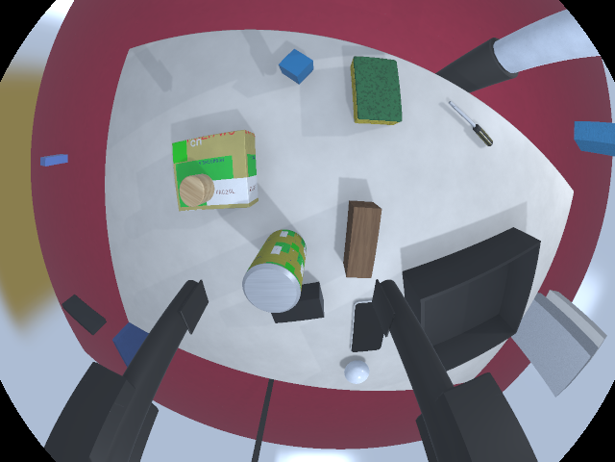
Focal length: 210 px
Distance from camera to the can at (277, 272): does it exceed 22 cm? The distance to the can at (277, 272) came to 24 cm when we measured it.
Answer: Yes
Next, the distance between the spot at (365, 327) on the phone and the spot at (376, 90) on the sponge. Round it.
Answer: Straight line: 45 cm.
